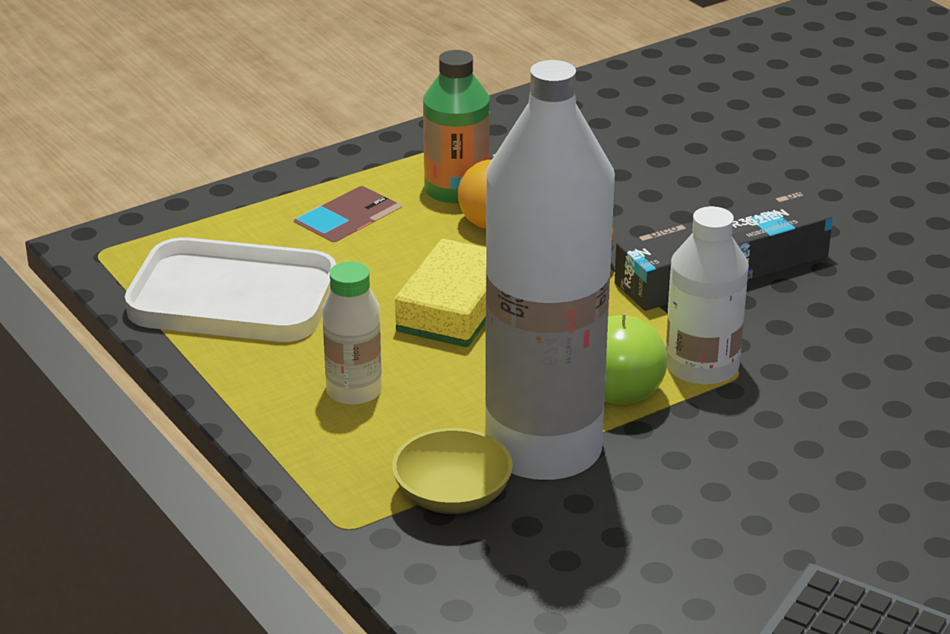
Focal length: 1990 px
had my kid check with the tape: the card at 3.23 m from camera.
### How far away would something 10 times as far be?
32.3 m

